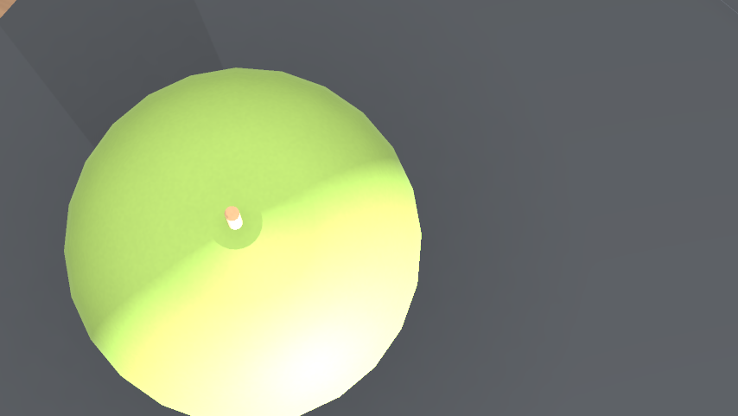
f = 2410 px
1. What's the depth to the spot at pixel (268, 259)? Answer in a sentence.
In camera coordinates, the spot at pixel (268, 259) has a depth of 0.41 m.
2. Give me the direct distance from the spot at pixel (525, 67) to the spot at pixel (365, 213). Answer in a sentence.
The Euclidean distance from the spot at pixel (525, 67) to the spot at pixel (365, 213) measures 0.07 m.
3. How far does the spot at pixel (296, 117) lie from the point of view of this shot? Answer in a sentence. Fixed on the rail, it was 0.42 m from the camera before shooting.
The spot at pixel (296, 117) is at a depth of 0.42 m.
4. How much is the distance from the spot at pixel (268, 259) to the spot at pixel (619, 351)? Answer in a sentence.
A straight line from the spot at pixel (268, 259) to the spot at pixel (619, 351) would be 0.09 m long.
